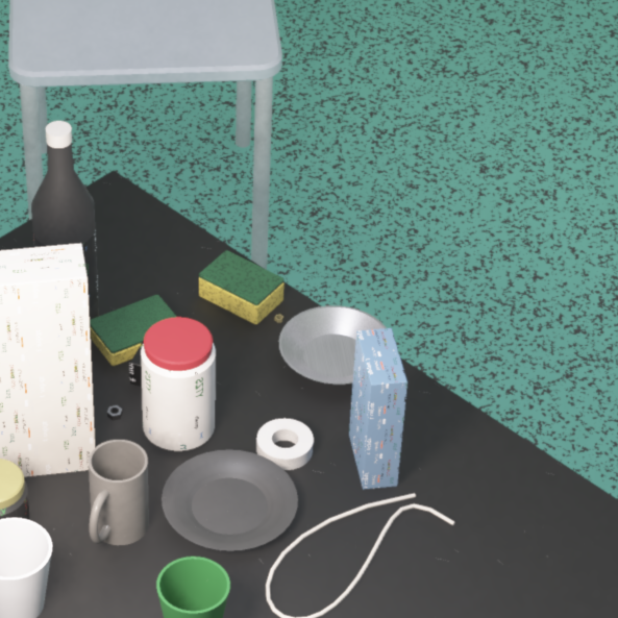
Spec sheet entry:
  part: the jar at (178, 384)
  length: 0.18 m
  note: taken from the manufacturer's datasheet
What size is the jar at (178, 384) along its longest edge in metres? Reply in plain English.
The longest visible dimension of the jar at (178, 384) is 0.18 m.
